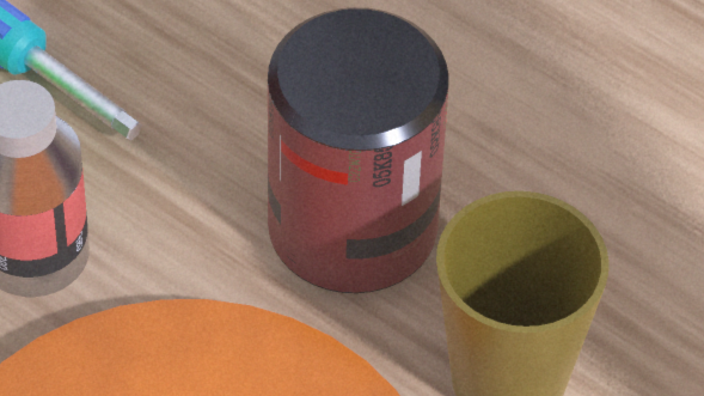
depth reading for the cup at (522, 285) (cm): 121.4
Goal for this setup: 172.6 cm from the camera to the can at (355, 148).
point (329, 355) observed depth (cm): 121.5
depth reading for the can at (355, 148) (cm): 116.3
